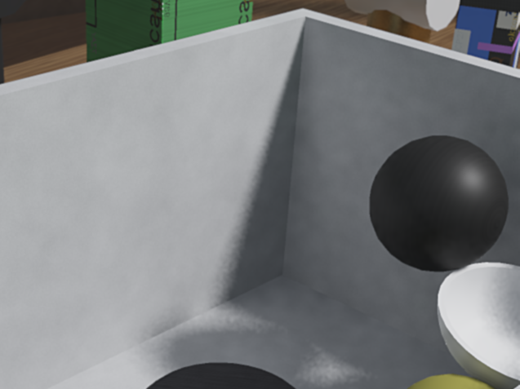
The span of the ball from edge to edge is 6.5 centimetres.
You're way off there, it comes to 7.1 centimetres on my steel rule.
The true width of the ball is 7.1 centimetres.
